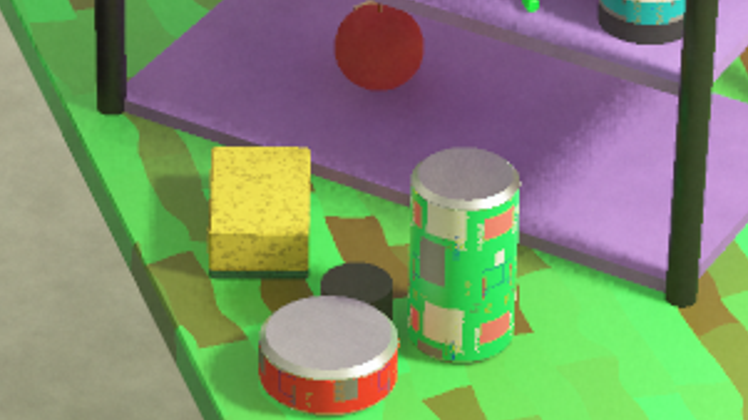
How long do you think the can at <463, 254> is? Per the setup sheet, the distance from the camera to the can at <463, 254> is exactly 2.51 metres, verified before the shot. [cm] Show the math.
Depth ≈ 251.0 cm (as stated)
Edge pixels: (460, 364), (466, 147)
Span in the image = sqrt((466 - 460)^2 + (364 - 147)^2) = 217 px
Focal length ≈ 4240 px
Actual span = depth * span in the image / focal length = 251.0 * 217 / 4240 = 12.8 cm
